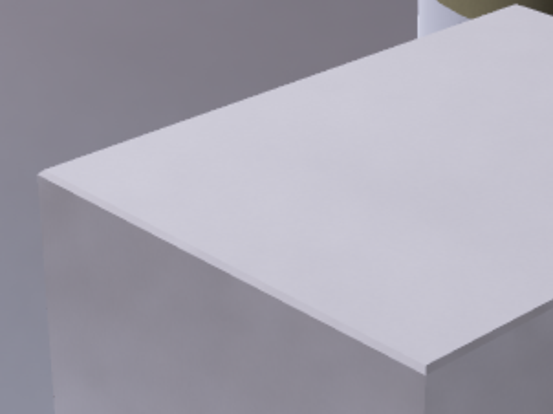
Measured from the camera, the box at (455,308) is 24 cm away.
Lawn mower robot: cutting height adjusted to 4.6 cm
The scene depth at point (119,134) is 41.6 cm.
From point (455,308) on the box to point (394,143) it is 5.5 cm.
